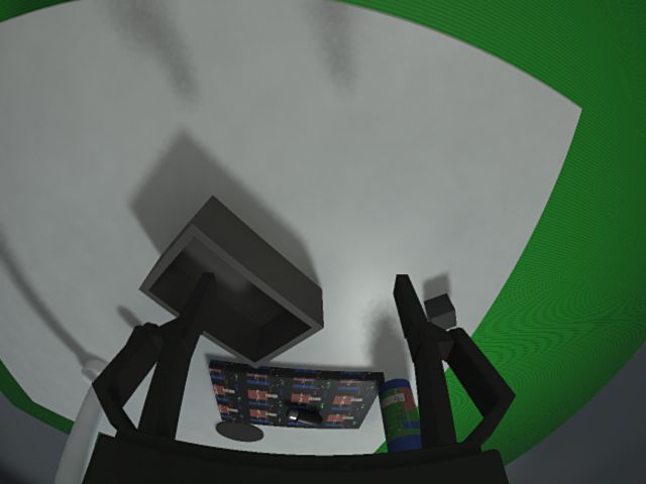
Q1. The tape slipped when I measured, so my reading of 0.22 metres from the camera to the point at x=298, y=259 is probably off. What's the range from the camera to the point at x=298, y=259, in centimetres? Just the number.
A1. 27.6

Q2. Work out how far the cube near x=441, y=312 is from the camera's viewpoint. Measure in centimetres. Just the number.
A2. 28.7

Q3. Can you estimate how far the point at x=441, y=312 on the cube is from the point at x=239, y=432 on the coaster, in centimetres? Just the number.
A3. 41.8

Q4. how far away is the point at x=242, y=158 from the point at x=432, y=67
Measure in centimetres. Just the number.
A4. 16.2

